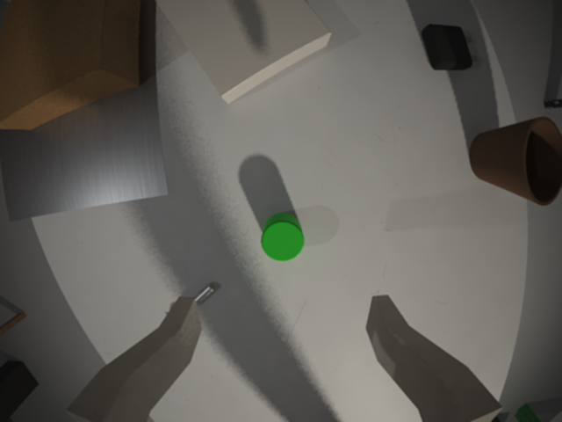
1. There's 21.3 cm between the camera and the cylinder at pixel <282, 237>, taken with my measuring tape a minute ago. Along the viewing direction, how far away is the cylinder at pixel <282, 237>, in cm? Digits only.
21.3
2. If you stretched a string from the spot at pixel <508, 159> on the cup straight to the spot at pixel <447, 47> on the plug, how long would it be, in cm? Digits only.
11.8
